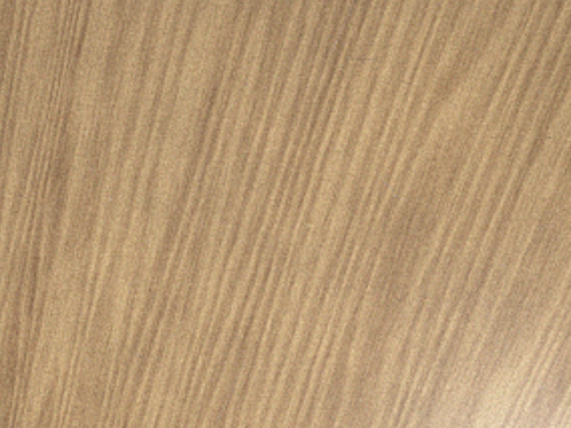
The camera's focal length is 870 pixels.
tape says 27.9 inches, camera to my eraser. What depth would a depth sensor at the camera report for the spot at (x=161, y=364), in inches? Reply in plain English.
13.6 inches, roughly.
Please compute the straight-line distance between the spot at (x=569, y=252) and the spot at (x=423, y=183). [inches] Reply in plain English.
Roughly 2.2 inches.
